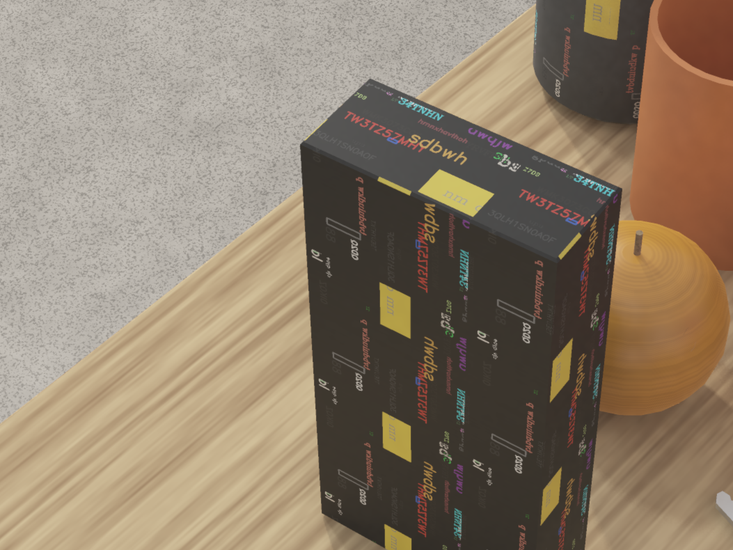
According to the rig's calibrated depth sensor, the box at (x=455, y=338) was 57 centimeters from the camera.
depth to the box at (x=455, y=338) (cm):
57
